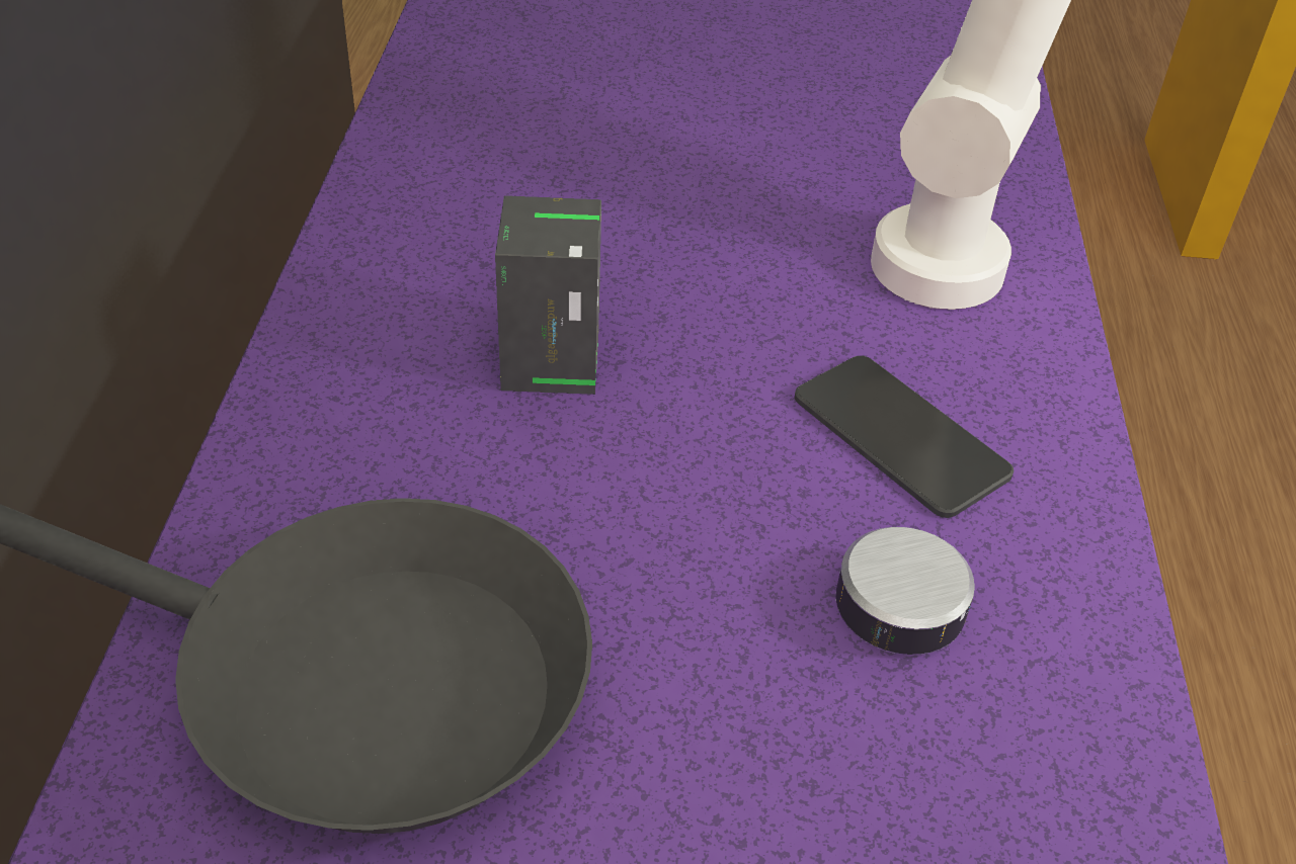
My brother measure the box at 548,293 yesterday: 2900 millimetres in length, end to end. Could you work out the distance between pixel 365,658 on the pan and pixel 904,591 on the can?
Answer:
Around 339 millimetres, point to point.
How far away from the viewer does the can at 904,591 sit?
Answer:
Maybe 877 millimetres.
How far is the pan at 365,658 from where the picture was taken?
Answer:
Around 860 millimetres.
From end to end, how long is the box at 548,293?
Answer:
2900 millimetres can't be right. It looks like about 144 millimetres.
